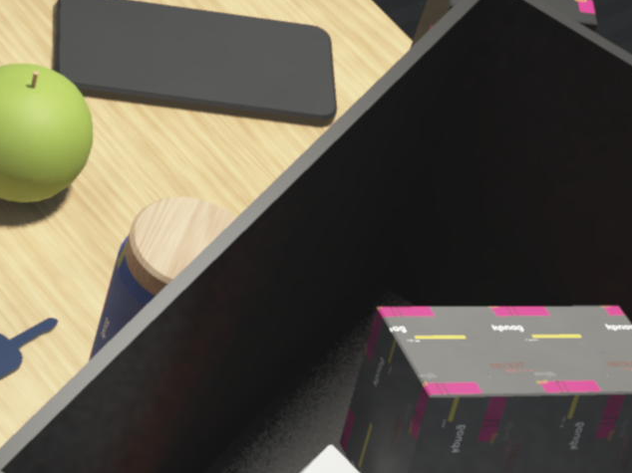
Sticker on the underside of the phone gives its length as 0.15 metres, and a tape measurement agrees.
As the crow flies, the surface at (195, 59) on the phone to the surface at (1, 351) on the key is 0.23 metres.
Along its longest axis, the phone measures 0.15 metres.
